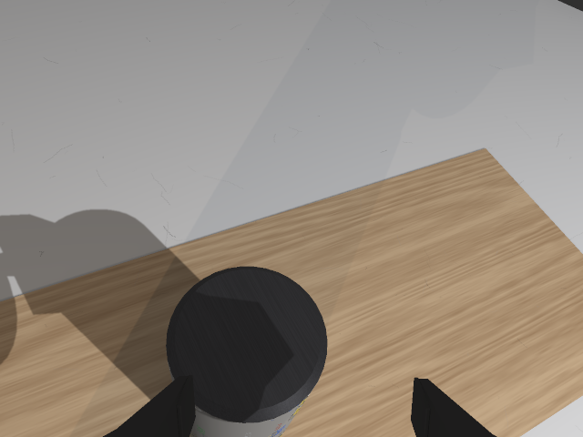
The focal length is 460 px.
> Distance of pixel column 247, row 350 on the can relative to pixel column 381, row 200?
9.5 in
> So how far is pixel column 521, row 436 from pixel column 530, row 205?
8.5 in
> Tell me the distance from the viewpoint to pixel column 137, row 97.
17.4 in
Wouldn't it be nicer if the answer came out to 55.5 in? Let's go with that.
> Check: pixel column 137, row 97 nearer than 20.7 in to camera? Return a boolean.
True
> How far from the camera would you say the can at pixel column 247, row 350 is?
8 in
